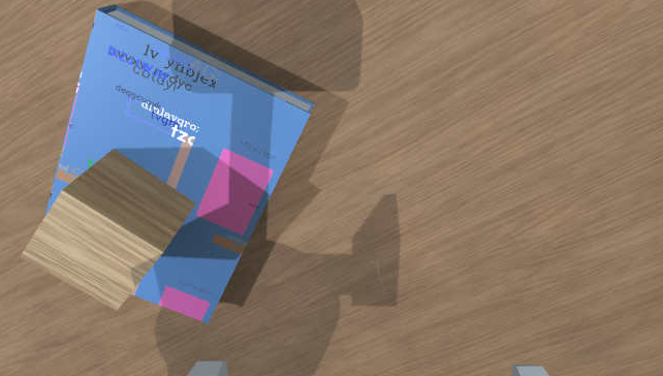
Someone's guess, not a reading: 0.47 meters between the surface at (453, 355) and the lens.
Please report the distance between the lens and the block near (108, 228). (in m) Around 0.246 meters.
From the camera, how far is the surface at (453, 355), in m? Around 0.362 meters.
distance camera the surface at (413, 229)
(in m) Around 0.312 meters.
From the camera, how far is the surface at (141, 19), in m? Around 0.263 meters.
